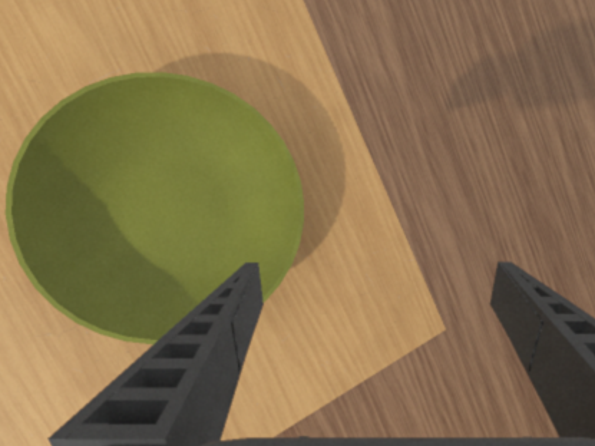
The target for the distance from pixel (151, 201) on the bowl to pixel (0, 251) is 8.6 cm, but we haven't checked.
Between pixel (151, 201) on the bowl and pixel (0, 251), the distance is 9.9 cm.
